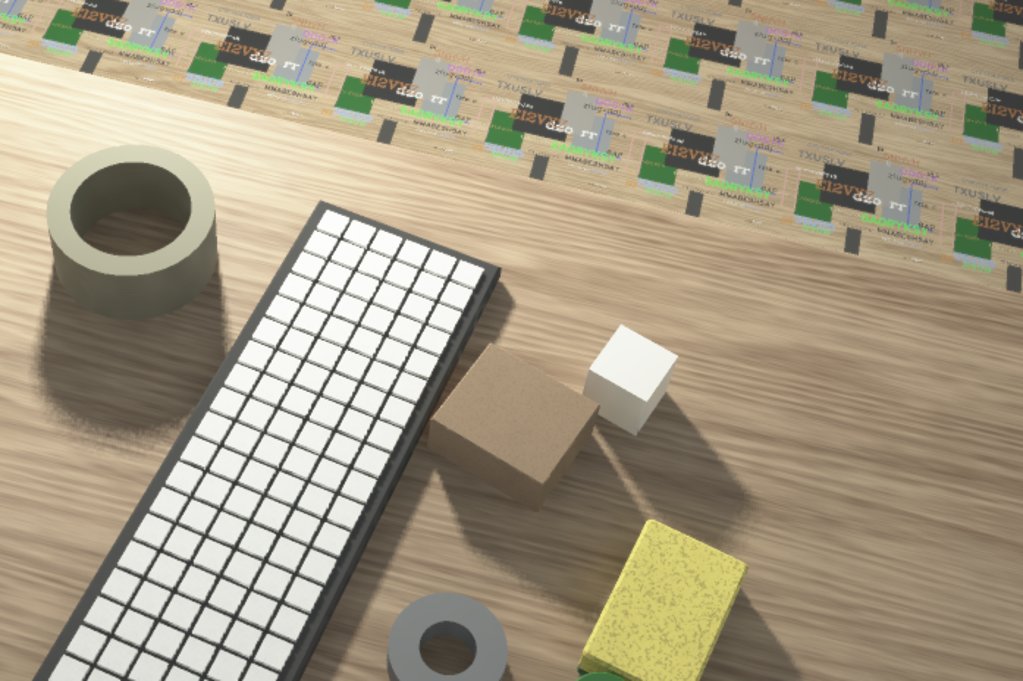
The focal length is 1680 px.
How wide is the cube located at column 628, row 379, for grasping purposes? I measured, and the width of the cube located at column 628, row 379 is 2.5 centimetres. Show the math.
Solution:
Physical size = 2.5 cm (from the question)
There's nothing to calculate: the width is 2.5 cm.
